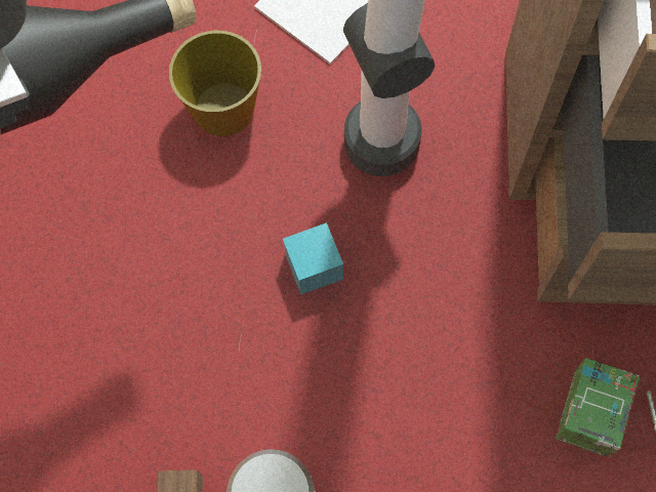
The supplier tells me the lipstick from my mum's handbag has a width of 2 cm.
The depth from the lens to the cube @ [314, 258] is 94.6 cm.
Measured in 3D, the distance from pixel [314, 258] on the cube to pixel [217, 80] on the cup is 22.2 cm.
